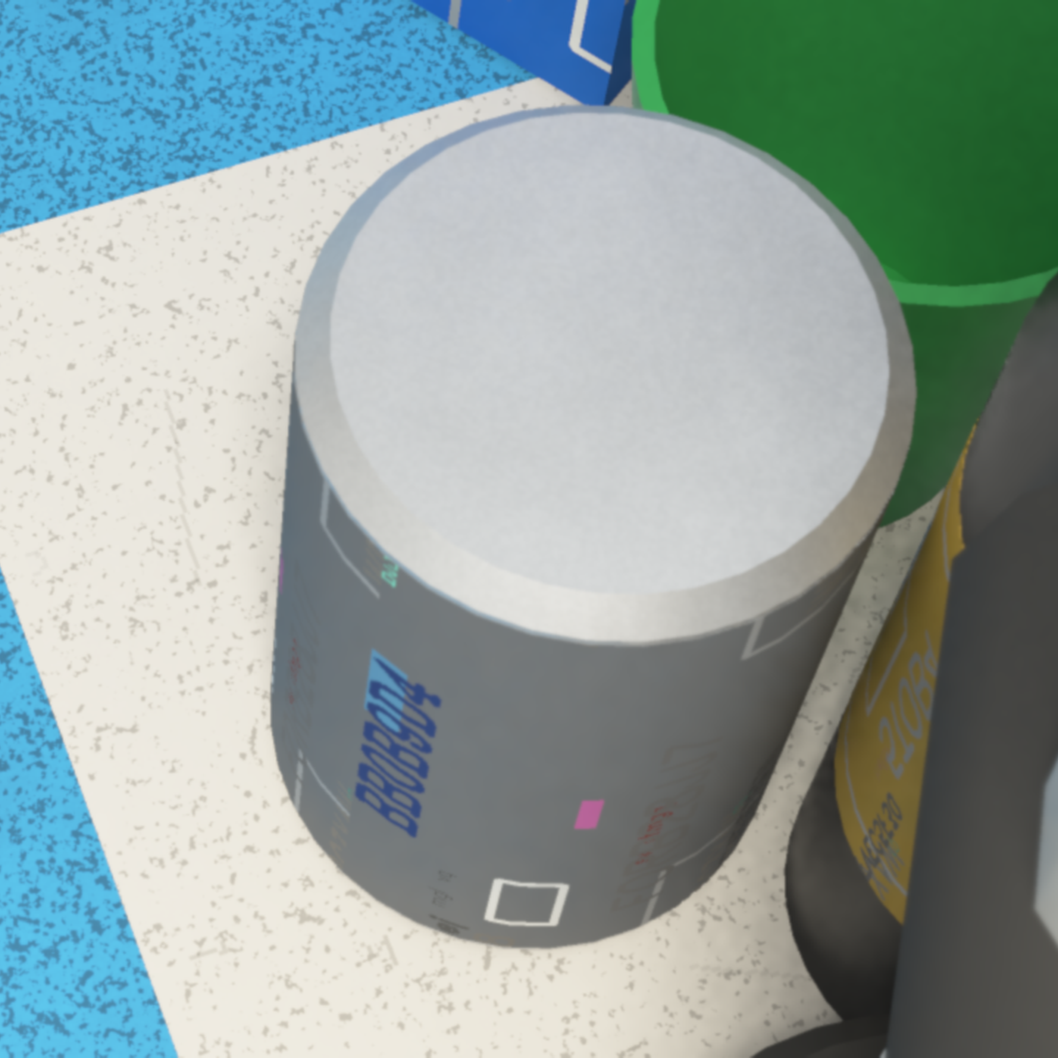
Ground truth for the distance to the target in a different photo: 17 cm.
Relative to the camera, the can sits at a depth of 36.3 cm.
